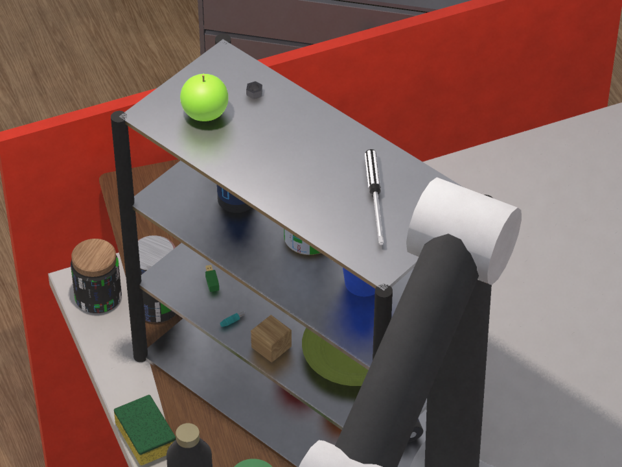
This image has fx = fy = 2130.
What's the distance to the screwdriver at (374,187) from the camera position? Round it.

I'd estimate 2.6 metres.

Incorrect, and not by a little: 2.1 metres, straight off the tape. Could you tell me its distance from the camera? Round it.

The depth is 2.1 metres.

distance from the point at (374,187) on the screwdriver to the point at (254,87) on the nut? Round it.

It comes to 0.2 metres.

